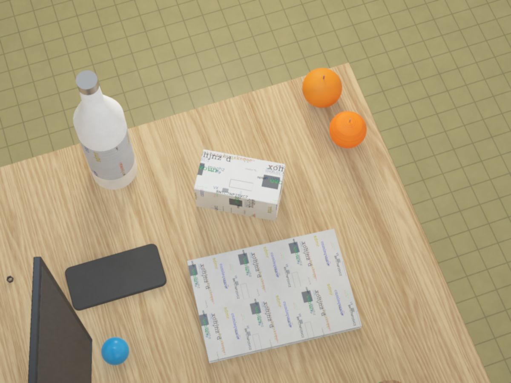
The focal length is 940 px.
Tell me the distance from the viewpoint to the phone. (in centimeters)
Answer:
Approximately 149 centimeters
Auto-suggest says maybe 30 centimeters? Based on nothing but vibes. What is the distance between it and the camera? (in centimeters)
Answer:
Approximately 149 centimeters
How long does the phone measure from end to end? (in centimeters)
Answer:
Approximately 15 centimeters
